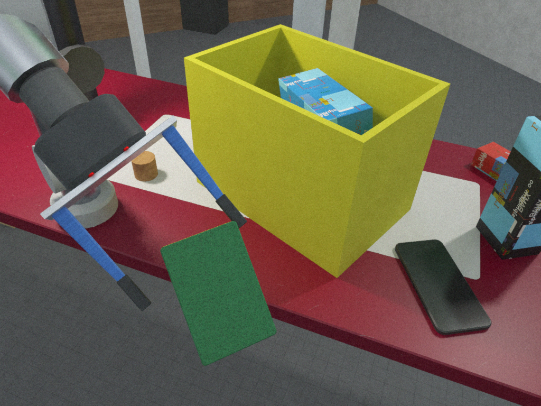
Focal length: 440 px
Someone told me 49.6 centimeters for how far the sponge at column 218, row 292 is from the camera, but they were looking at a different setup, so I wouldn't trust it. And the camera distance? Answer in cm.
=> 36.2
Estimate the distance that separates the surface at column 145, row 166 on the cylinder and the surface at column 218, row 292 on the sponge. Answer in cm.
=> 42.4
